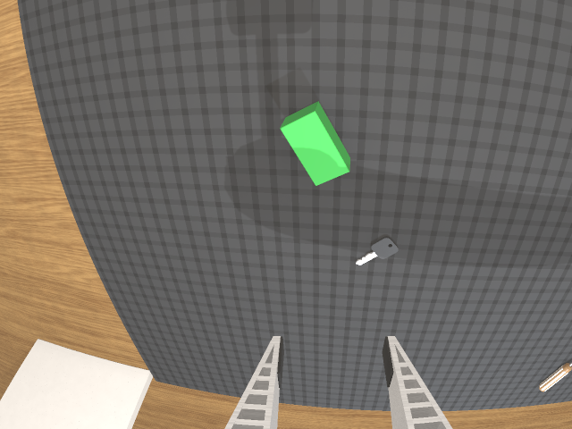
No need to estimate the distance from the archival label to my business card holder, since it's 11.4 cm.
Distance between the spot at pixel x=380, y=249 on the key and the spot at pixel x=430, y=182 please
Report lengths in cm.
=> 8.3
